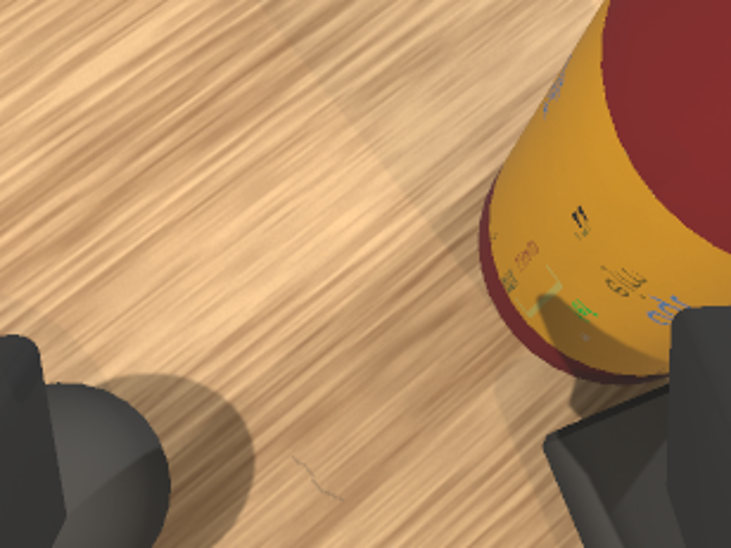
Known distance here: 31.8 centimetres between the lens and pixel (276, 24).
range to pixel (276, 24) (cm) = 31.8
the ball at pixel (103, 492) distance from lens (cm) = 25
